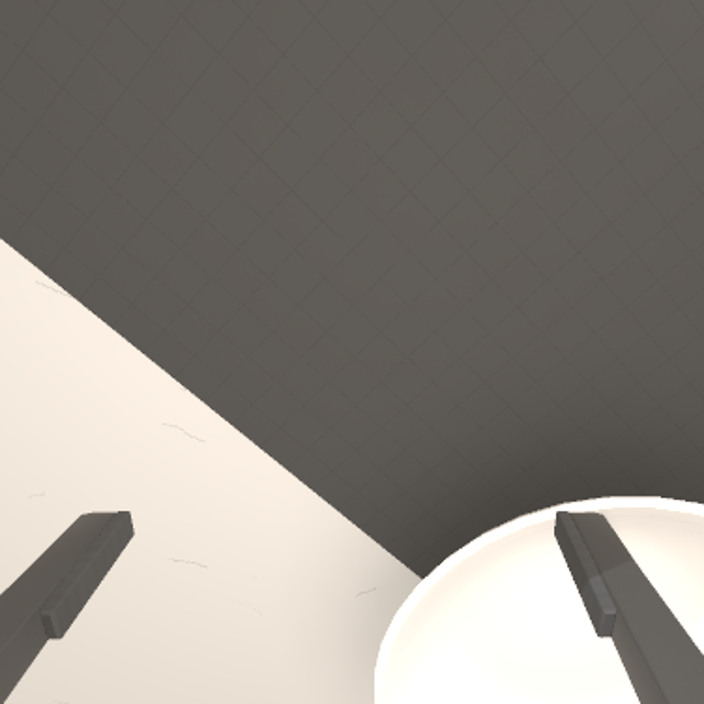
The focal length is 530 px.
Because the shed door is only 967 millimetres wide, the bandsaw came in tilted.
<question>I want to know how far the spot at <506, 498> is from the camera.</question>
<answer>151 millimetres.</answer>
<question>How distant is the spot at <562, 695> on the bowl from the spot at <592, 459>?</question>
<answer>88 millimetres.</answer>
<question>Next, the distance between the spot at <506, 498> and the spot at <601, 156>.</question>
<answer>94 millimetres.</answer>
